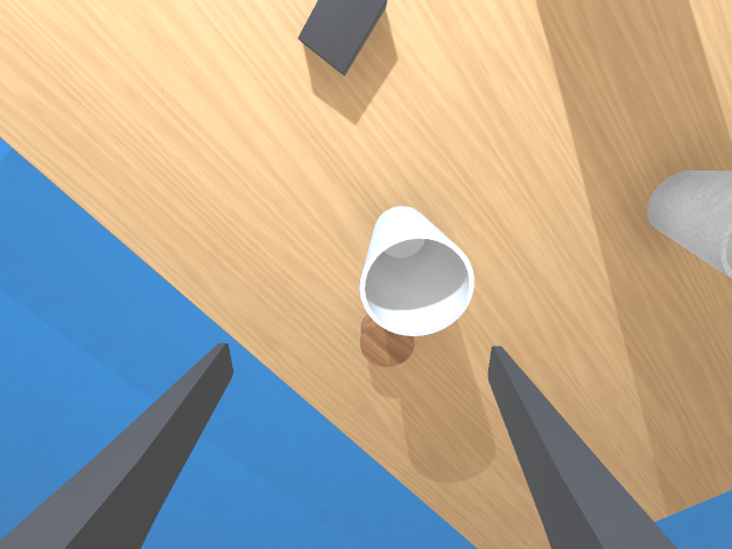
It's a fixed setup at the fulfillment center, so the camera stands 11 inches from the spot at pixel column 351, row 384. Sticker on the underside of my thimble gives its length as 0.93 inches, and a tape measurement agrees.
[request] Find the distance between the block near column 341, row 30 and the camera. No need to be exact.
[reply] 7 inches
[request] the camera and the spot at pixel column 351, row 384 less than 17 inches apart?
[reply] Yes
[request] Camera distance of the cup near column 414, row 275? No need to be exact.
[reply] 8 inches
